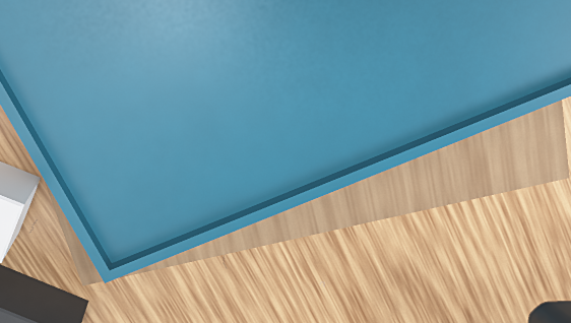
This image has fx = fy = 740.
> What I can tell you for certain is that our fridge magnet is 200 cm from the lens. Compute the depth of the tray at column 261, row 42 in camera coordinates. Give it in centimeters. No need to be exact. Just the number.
35
